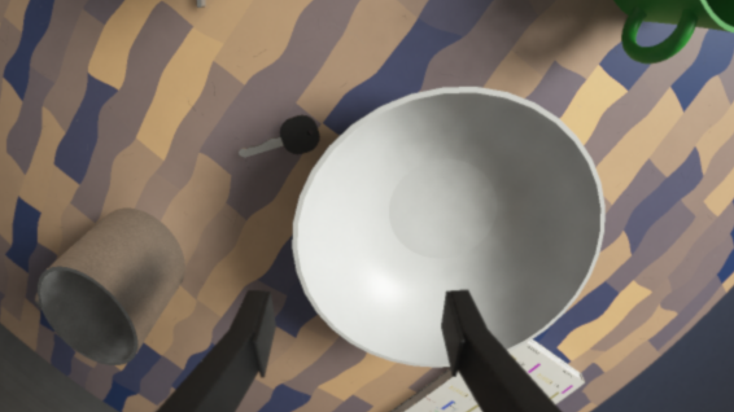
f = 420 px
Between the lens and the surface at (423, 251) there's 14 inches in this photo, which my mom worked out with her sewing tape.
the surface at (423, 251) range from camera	14 inches
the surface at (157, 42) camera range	11.3 inches
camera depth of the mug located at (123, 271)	11.3 inches
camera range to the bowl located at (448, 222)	13.5 inches
